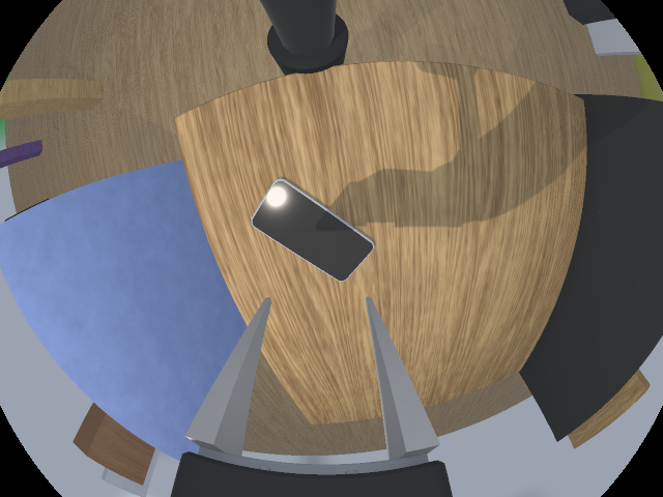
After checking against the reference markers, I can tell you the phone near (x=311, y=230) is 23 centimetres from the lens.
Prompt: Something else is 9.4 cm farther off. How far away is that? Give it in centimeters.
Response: 32.4

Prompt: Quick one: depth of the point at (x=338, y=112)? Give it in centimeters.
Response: 18.7

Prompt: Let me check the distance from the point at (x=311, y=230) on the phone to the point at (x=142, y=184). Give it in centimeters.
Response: 49.5

